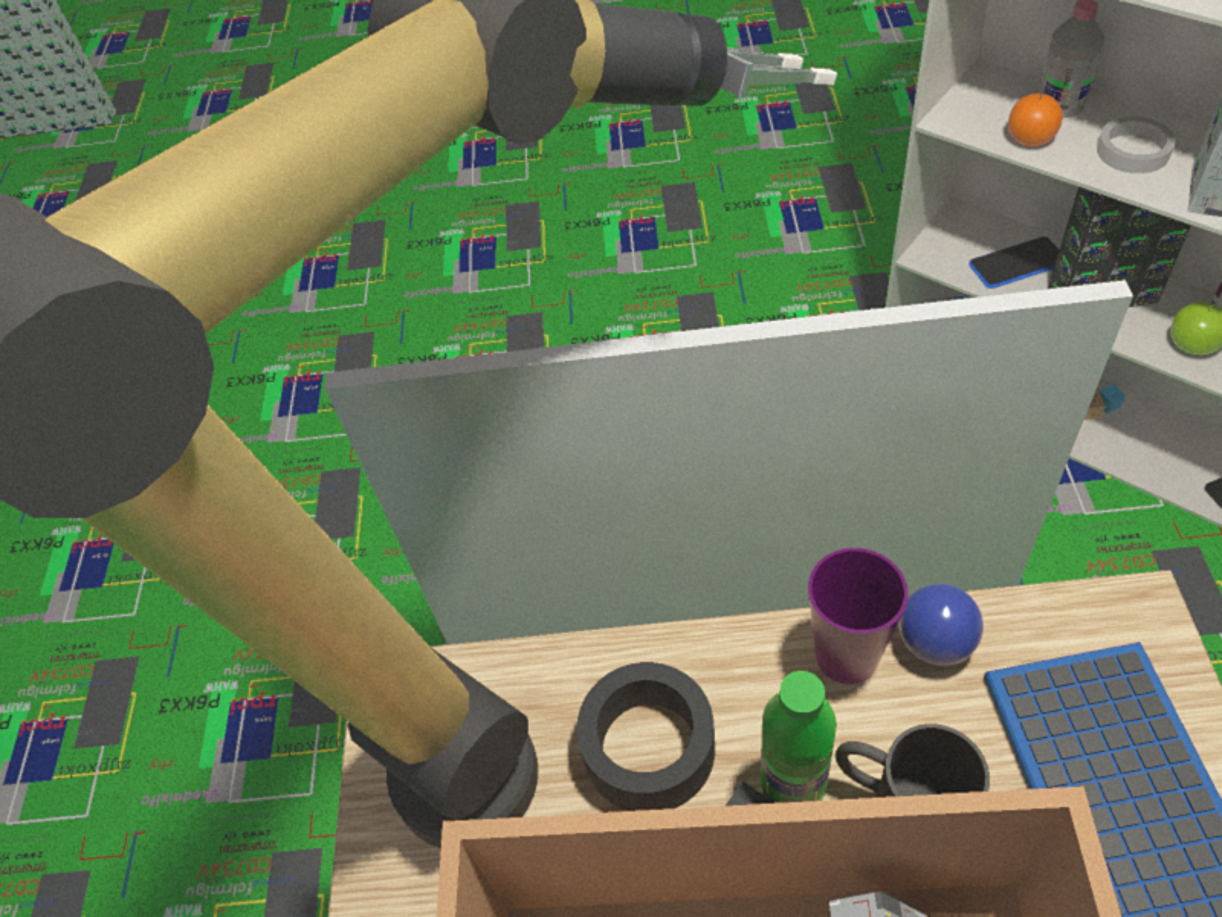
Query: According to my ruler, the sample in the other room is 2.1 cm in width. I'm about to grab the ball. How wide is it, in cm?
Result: I'd say 6.2 cm.
